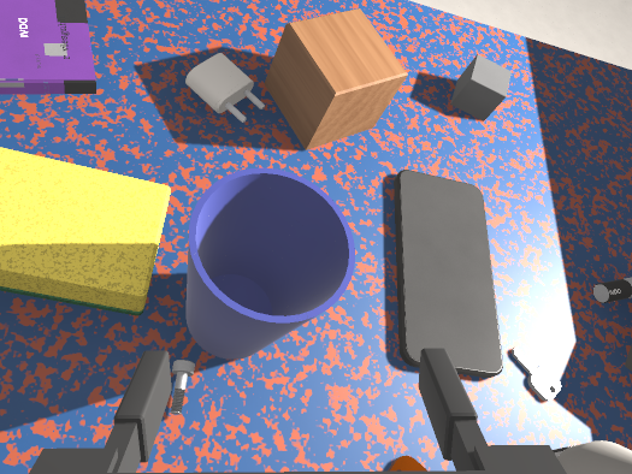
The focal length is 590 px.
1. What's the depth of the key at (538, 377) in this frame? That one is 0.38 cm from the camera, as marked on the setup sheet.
That 0.38 cm doesn't fit this picture. I'd estimate 0.383 m.
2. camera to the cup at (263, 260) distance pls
0.33 m
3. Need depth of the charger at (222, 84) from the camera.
0.392 m
